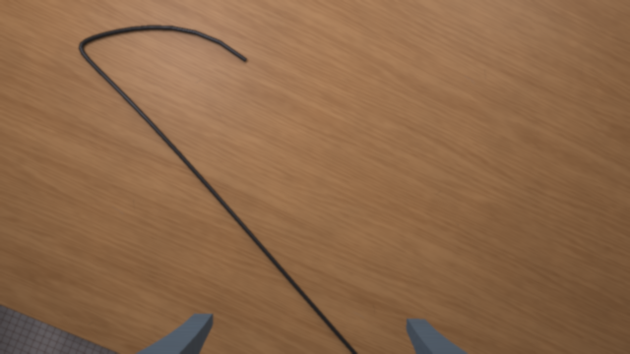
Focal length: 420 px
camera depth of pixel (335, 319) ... 43.4 cm
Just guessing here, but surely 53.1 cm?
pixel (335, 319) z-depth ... 43.4 cm
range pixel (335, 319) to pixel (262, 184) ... 16 cm
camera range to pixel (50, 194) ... 41.4 cm
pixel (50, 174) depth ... 41.3 cm
